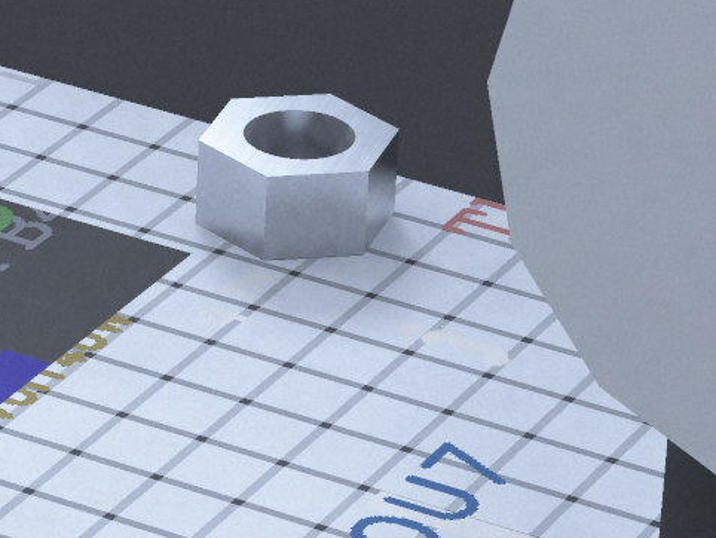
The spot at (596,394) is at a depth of 92.5 centimetres.
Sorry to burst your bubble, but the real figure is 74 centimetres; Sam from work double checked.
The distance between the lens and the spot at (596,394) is 74 centimetres.
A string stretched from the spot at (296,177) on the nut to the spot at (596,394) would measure 5.7 centimetres.
